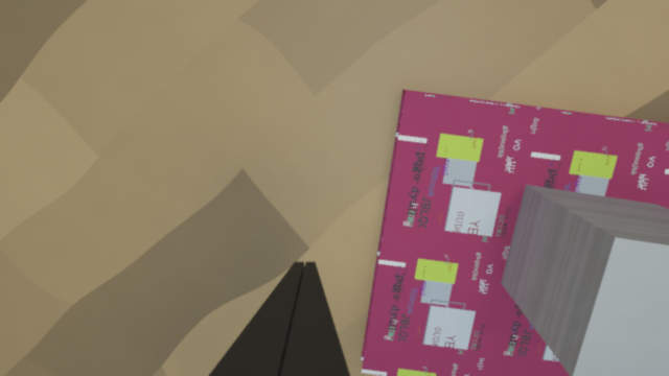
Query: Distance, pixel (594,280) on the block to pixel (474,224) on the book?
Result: About 0.073m, straight-line.
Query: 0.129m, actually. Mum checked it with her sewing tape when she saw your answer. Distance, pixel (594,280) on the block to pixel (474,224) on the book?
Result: 0.129m
